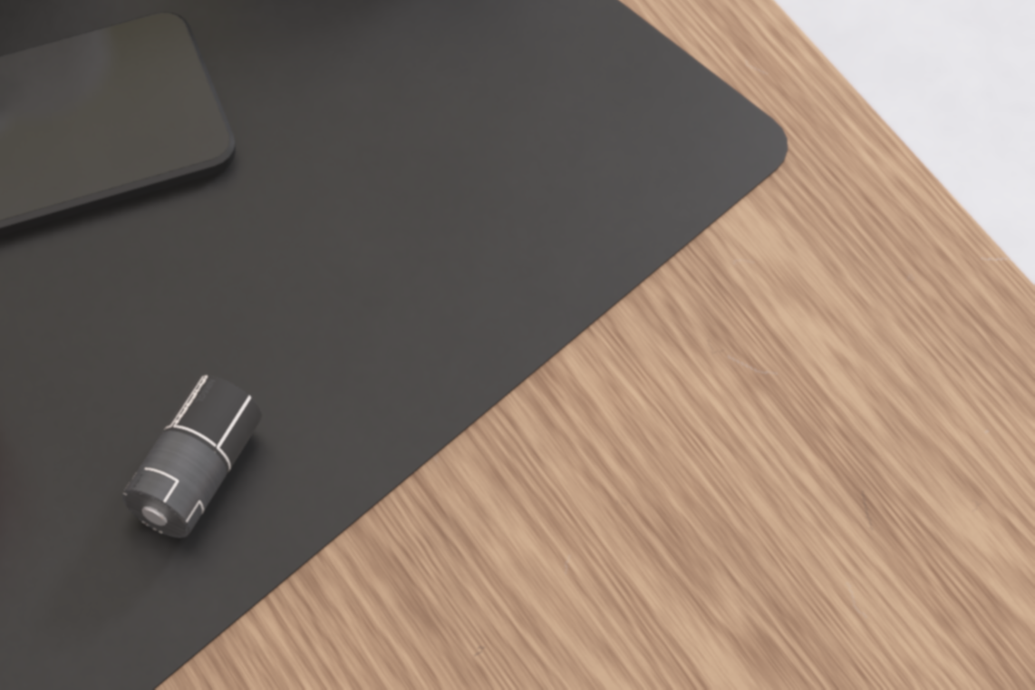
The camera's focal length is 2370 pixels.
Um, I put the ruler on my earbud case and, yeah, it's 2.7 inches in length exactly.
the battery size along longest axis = 2.2 inches.
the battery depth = 31.1 inches.
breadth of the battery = 1 inch.
